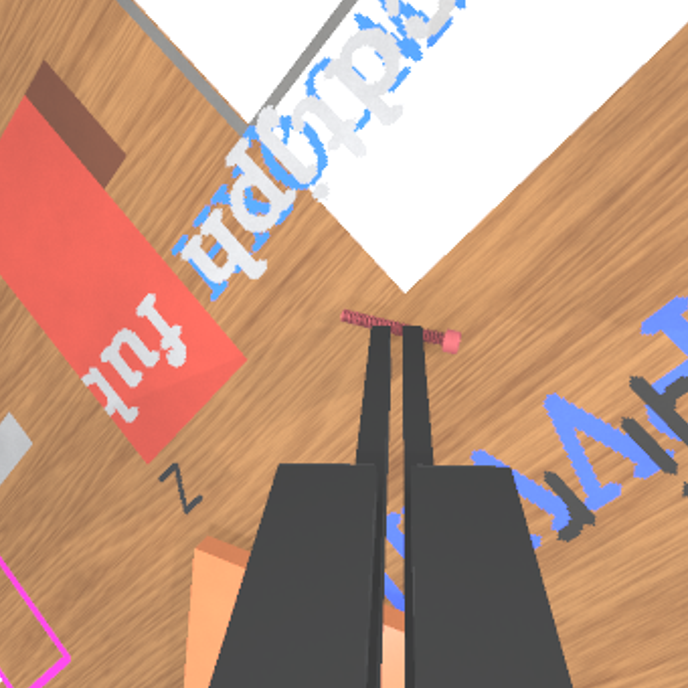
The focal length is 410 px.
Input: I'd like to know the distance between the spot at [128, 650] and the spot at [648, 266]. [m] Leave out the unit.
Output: 0.231
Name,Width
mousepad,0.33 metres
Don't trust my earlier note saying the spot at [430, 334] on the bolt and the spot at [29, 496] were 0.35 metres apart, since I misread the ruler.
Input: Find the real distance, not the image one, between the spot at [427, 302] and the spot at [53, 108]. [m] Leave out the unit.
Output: 0.147
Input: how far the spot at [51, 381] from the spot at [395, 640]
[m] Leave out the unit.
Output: 0.153
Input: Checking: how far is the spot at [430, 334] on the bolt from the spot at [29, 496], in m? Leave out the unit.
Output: 0.184
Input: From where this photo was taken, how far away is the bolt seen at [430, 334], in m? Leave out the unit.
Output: 0.108
